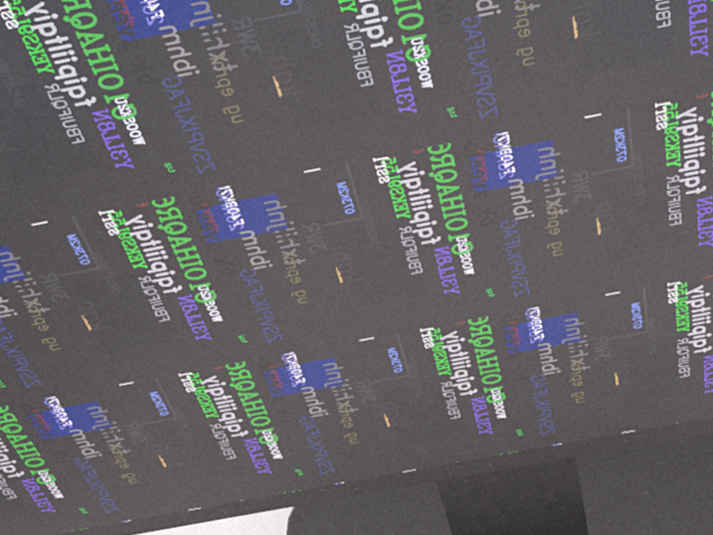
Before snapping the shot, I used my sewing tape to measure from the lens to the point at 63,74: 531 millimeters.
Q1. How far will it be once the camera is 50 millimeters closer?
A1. It works out to 481 millimeters.

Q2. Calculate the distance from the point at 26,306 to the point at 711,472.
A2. A string stretched from the point at 26,306 to the point at 711,472 would measure 450 millimeters.

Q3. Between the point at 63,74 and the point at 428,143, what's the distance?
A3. As the crow flies, the point at 63,74 to the point at 428,143 is 136 millimeters.

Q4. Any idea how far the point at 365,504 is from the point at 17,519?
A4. In the real scene, the point at 365,504 and the point at 17,519 are separated by 252 millimeters, point to point.

